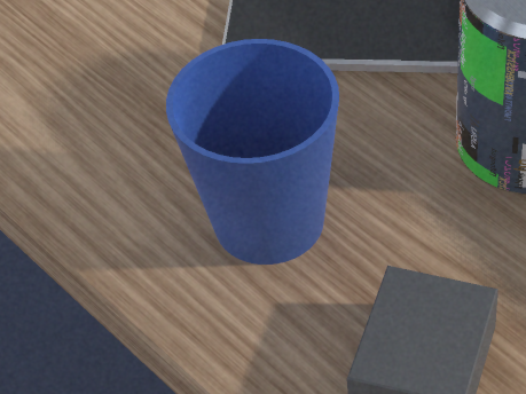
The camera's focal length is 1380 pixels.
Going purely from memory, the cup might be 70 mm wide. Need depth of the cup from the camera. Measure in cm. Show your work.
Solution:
Real size ~ 6.9 cm
Endpoints: (193, 178), (336, 119)
Size in the image = sqrt((336 - 193)**2 + (178 - 119)**2) = 155 px
Depth = focal length * real size / size in the image = 1380 * 6.9 / 155 = 61.4 cm
